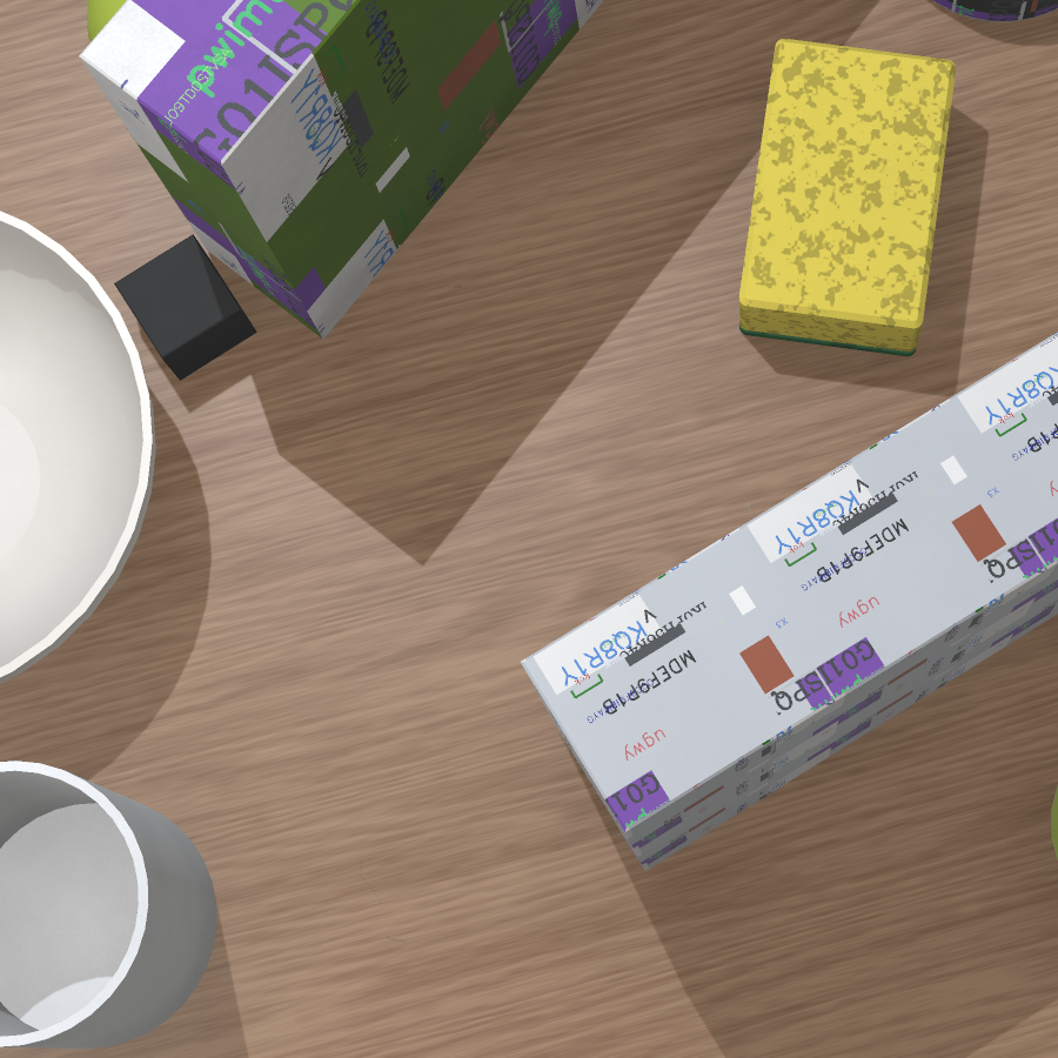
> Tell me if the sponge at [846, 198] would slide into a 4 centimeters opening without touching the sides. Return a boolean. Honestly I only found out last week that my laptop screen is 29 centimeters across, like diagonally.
False.
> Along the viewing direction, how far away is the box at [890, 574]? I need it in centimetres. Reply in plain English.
About 79 centimeters.
